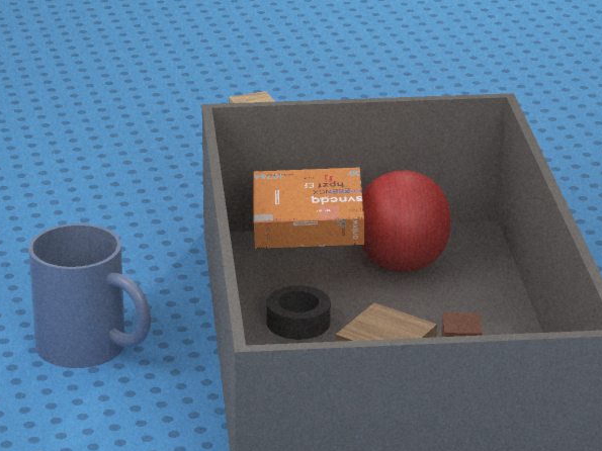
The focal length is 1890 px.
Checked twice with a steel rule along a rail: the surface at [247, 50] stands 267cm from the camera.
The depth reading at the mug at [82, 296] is 191cm.
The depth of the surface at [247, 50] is 267cm.
